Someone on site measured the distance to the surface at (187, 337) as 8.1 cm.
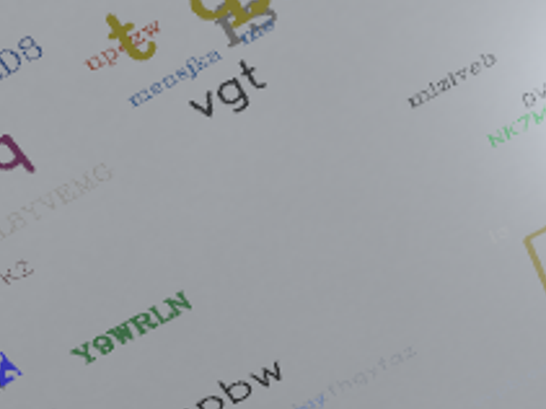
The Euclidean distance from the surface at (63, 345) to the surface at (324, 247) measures 1.7 cm.
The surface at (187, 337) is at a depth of 8.1 cm.
